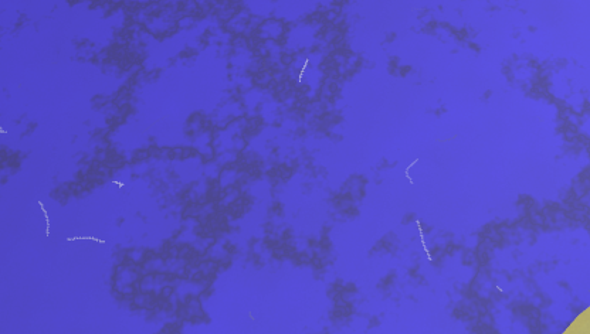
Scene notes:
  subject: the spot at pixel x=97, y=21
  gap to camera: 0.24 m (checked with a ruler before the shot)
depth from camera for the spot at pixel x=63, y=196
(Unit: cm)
21.5 cm
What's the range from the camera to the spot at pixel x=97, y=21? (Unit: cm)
24 cm
